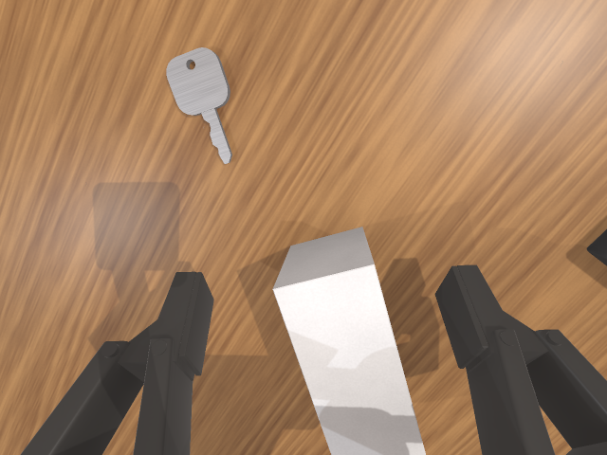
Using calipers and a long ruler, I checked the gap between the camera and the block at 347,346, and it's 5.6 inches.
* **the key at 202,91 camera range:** 6.8 inches
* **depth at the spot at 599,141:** 6.5 inches
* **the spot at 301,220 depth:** 7.5 inches
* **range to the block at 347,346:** 5.6 inches
